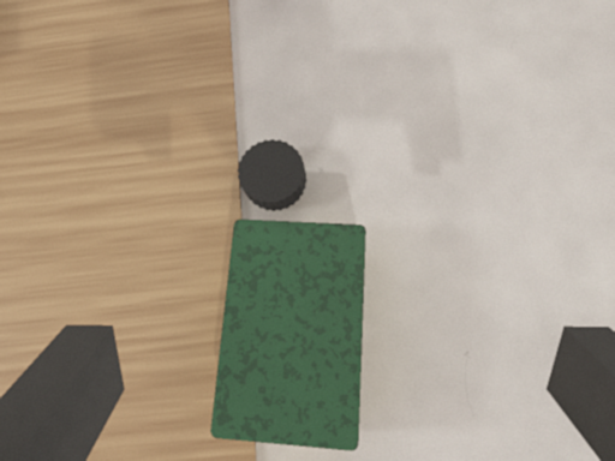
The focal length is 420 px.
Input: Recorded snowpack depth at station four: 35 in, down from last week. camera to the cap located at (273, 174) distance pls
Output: Roughly 8 in.
